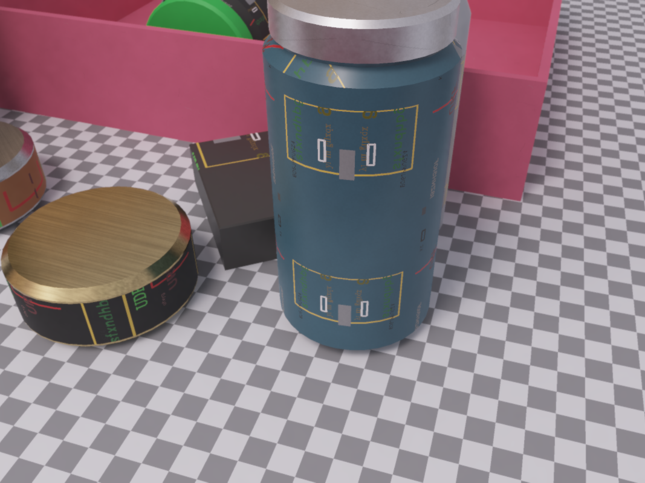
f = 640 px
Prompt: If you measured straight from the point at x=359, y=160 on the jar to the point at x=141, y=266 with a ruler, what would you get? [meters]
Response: 0.116 m

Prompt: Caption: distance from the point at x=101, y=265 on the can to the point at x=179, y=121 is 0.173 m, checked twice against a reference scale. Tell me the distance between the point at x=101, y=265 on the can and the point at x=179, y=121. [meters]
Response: 0.173 m

